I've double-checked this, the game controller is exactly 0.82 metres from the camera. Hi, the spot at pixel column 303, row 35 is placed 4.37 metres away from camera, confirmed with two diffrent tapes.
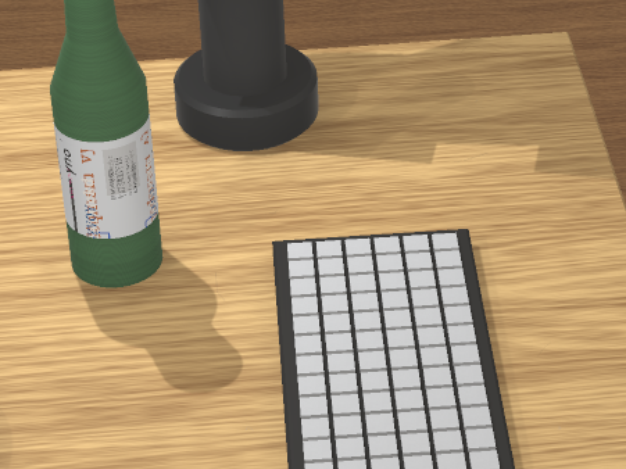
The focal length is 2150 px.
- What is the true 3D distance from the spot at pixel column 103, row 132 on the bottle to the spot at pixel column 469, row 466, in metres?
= 0.4
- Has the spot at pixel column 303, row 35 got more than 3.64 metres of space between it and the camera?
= Yes
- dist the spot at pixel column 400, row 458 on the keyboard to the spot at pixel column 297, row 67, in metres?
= 0.51
